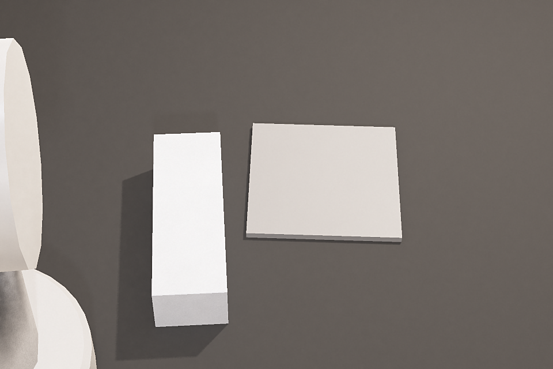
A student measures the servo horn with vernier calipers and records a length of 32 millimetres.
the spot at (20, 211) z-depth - 475 millimetres
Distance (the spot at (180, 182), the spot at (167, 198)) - 15 millimetres
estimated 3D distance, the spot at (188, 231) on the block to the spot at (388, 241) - 136 millimetres
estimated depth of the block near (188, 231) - 678 millimetres
